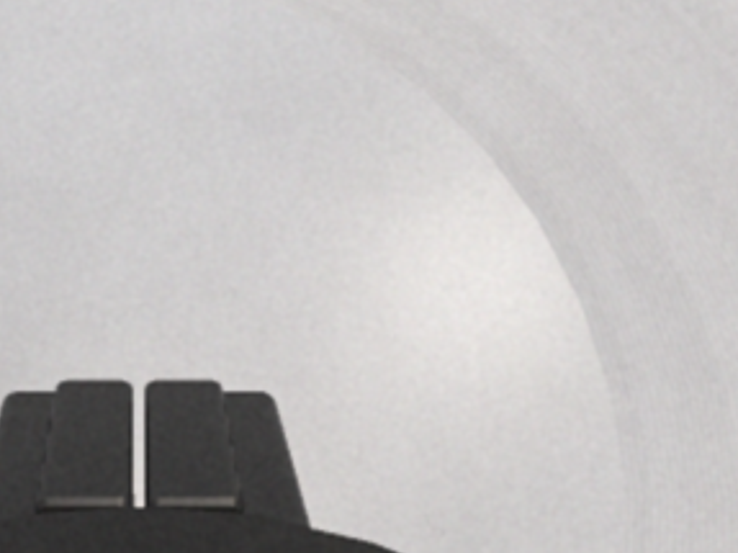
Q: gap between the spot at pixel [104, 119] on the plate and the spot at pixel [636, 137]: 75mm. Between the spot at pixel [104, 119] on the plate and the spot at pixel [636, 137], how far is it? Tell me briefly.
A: It comes to 75mm.
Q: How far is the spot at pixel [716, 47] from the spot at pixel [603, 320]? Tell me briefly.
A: I get 41mm.
